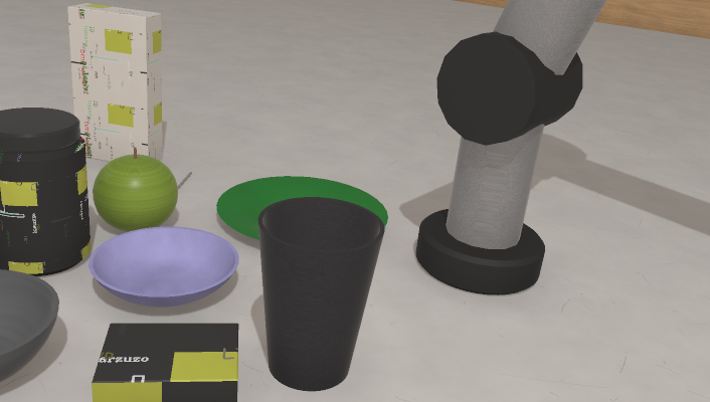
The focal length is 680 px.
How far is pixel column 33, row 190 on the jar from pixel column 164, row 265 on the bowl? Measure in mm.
123 millimeters

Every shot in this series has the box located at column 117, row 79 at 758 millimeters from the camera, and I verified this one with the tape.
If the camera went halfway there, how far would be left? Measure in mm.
379 millimeters

